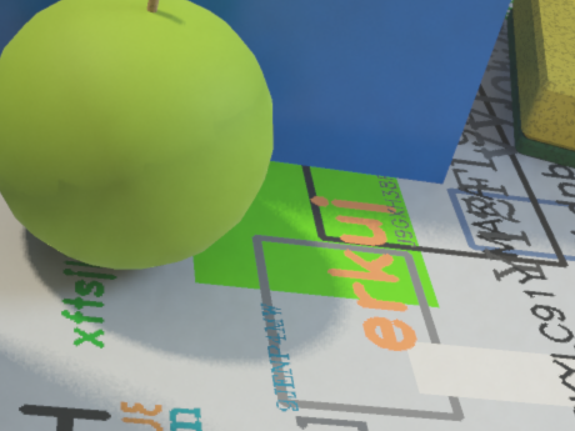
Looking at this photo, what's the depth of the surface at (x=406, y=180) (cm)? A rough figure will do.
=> 38
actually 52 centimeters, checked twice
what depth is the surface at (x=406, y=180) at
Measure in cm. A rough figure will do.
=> 52
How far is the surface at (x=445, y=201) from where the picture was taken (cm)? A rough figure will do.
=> 51
